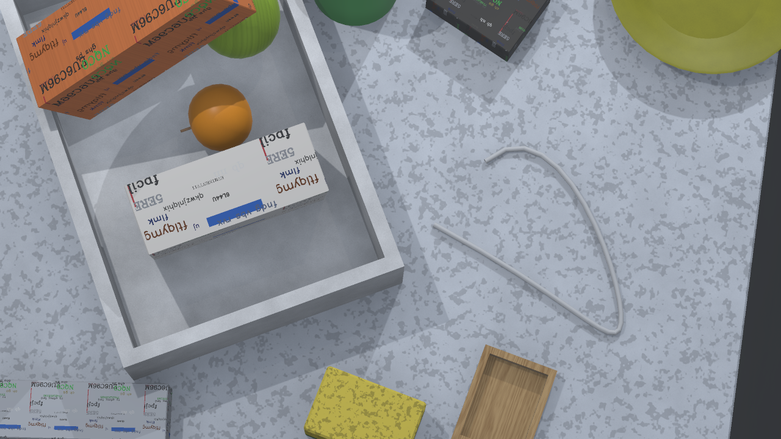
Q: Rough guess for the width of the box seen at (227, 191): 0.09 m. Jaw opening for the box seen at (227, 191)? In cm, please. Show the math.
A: Depth: about 158.6 cm
Edge pixels: (214, 154), (240, 228)
Size in the image = sqrt((240 - 214)^2 + (228 - 154)^2) = 78 px
Focal length: about 1810 px
Actual size = depth * size in the image / focal length = 158.6 * 78 / 1810 = 6.8 cm
